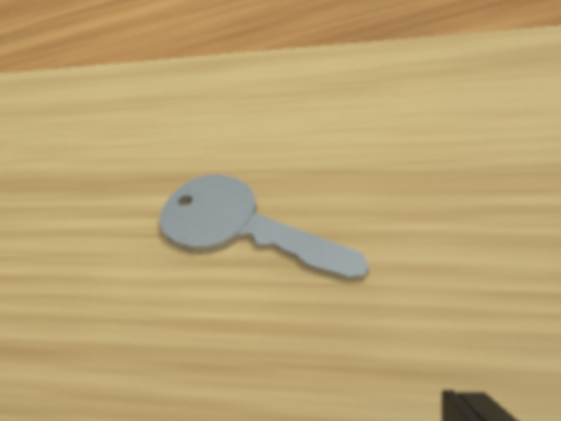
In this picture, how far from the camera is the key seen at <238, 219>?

It's 207mm away.

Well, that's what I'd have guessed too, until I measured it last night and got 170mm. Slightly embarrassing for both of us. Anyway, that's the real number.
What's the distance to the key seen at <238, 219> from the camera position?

Depth: 170mm.

